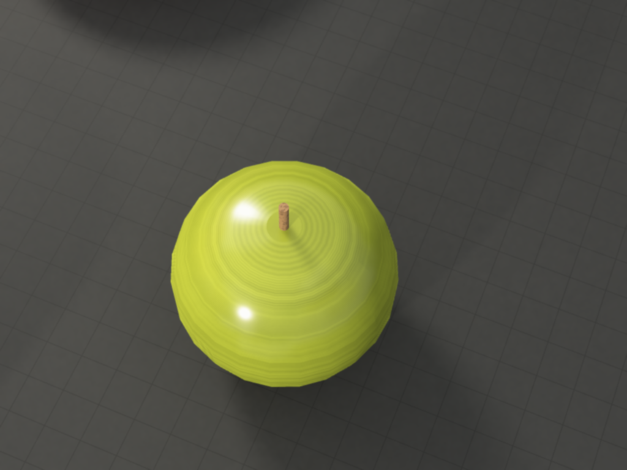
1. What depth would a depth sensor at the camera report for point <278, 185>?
Approx. 28.7 centimeters.
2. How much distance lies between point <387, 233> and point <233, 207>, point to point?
Approx. 4.2 centimeters.
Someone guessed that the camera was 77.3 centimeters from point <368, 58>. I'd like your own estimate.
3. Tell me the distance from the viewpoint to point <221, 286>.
Approx. 27.9 centimeters.
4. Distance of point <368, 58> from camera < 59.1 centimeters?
Yes.
